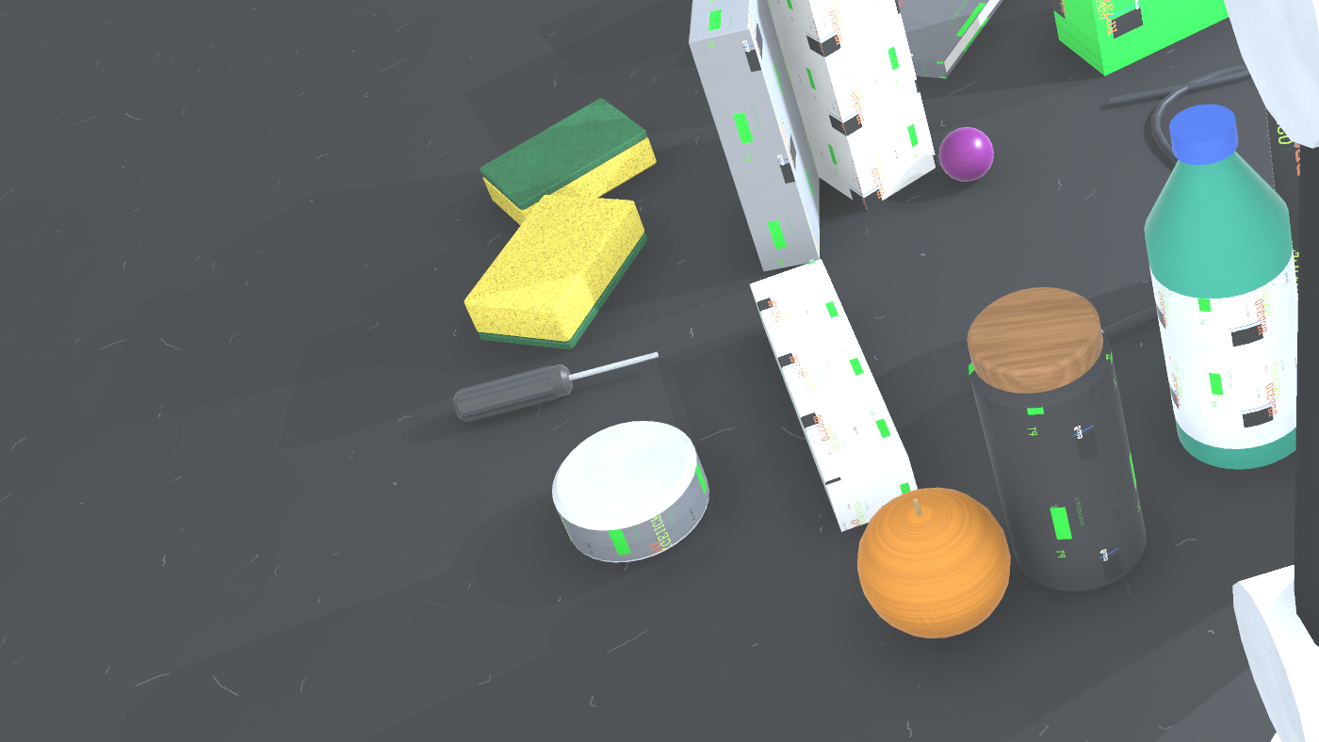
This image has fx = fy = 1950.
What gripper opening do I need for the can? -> 0.083 m.
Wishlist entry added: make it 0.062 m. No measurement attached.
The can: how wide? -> 0.083 m.
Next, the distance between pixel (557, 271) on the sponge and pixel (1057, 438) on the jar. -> 0.442 m.
